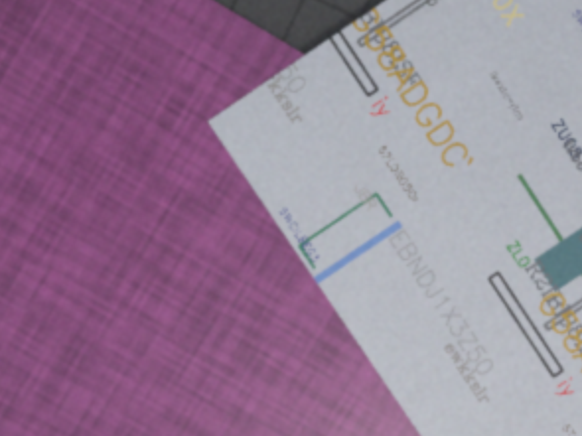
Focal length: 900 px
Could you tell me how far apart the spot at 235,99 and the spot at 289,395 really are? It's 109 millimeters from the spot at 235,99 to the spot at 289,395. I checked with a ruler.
A straight line from the spot at 235,99 to the spot at 289,395 would be 109 millimeters long.
